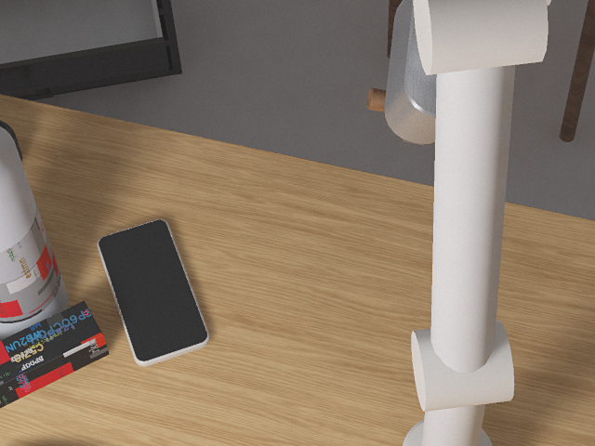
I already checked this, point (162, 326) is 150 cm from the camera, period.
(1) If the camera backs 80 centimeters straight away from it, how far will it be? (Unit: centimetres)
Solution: 230 centimeters
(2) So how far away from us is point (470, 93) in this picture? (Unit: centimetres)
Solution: 94 centimeters
